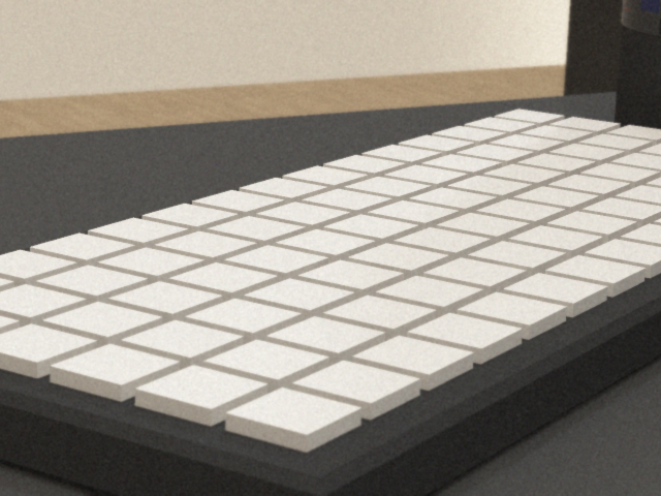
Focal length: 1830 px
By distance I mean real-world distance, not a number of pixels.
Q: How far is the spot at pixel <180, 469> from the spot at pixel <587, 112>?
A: About 0.405 meters, straight-line.
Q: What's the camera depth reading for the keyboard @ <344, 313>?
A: 0.354 meters.
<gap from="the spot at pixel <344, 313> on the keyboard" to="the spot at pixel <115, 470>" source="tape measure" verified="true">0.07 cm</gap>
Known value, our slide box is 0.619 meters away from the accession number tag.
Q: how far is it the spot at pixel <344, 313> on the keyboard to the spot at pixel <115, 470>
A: It looks closer to 0.07 meters, so I'd double-check that 0.07 cm.
